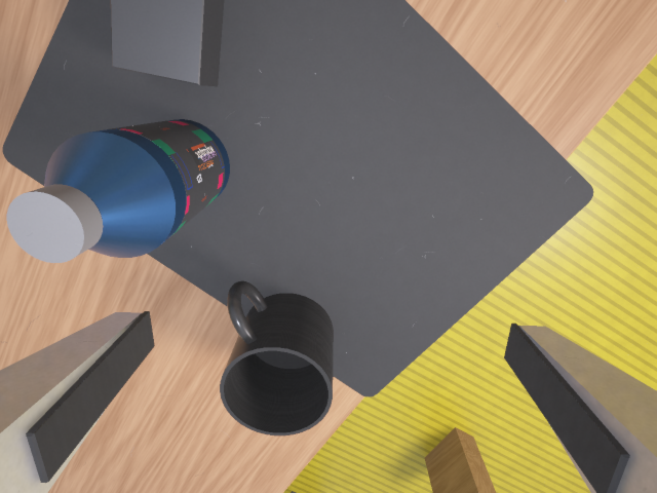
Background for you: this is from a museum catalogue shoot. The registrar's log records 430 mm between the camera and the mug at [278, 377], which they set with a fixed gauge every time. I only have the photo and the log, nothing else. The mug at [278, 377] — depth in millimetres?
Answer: 430 mm.
